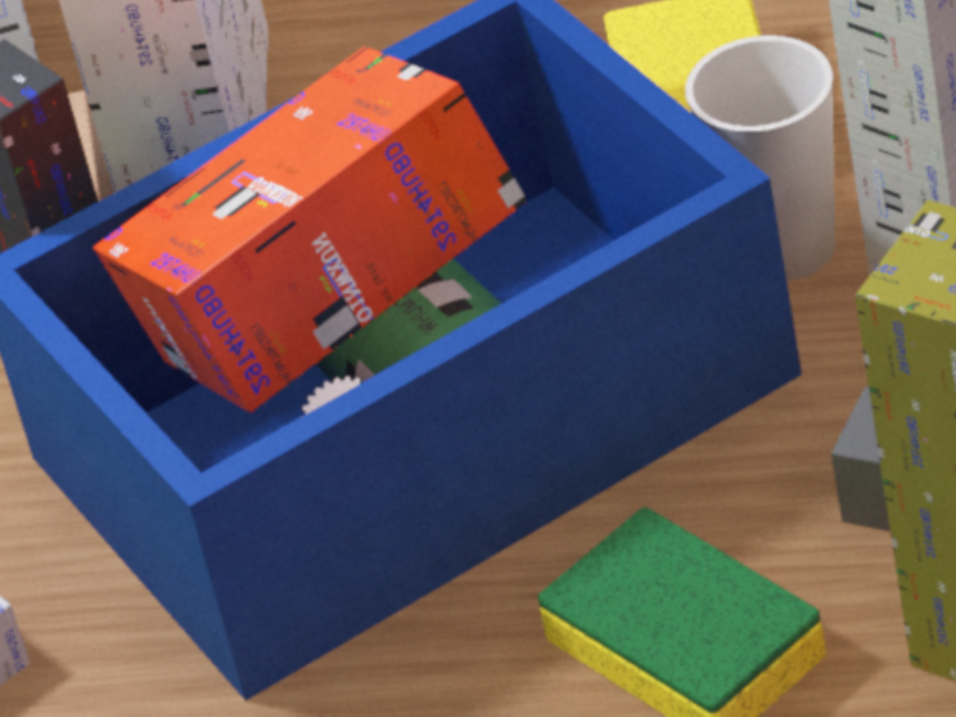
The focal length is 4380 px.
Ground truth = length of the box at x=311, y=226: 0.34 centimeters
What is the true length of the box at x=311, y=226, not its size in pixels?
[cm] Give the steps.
0.34 centimeters can't be right, so I'll go by the picture.
Depth ≈ 192.8 cm
Endpoints: (154, 343), (470, 108)
Apparent span = √((470 − 154)² + (343 − 108)²) = 394 px
Physical span = depth × apparent span ÷ focal length = 192.8 × 394 ÷ 4380 = 17.3 cm
